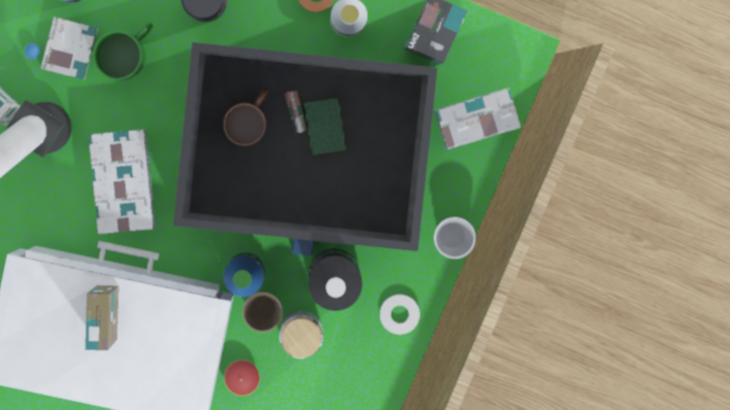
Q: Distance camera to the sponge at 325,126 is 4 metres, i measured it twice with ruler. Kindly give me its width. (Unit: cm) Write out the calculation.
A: Depth = 400.0 cm (from the question)
Endpoints: (309, 128), (341, 123)
Apparent size = √((341 - 309)² + (128 - 123)²) = 32 px
Focal length ≈ 2380 px
Actual size = depth · apparent size / focal length = 400.0 · 32 / 2380 = 5.4 cm
